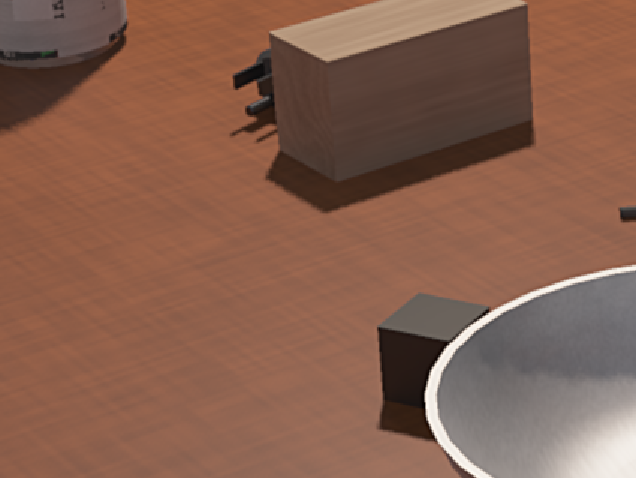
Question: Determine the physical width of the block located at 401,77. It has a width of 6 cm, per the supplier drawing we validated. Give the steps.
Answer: Physical size ≈ 6.0 cm (as stated)
There's nothing to calculate: the width is 6.0 cm.
